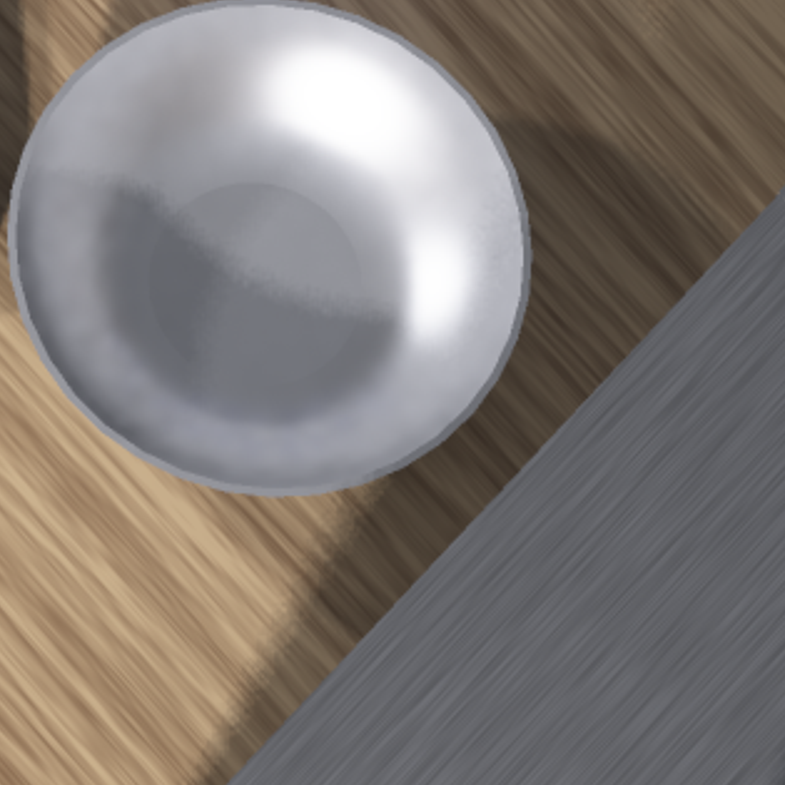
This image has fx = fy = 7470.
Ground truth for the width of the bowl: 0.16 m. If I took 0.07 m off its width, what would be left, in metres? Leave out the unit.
0.09
